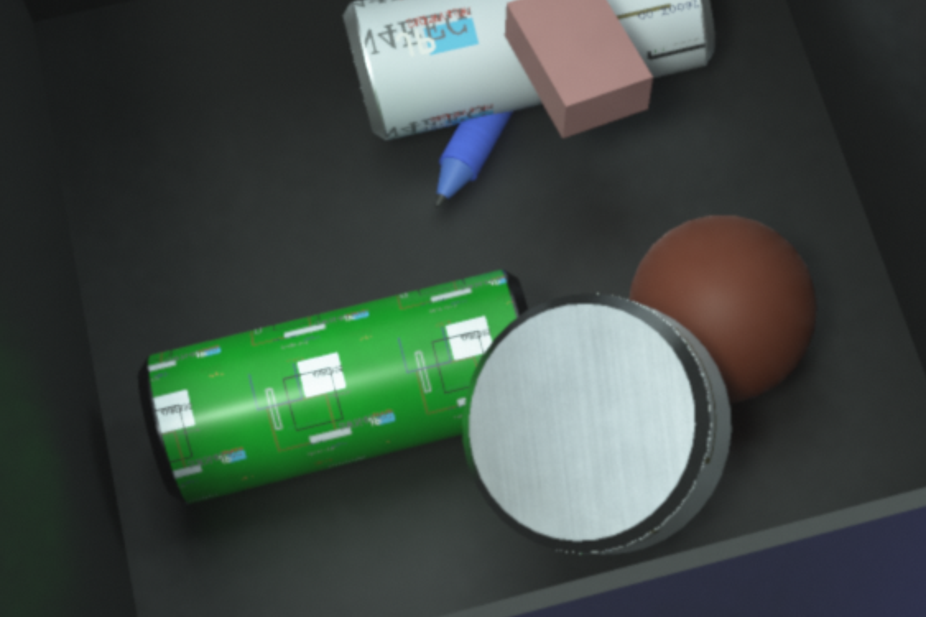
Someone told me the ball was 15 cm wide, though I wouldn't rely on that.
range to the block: 82.2 cm
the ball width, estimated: 6.3 cm
